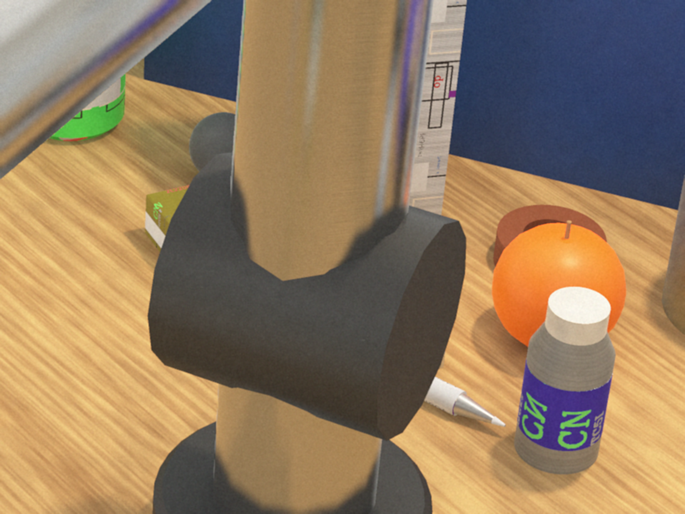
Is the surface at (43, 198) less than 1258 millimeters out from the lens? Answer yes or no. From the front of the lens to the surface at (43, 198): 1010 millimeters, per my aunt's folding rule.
yes
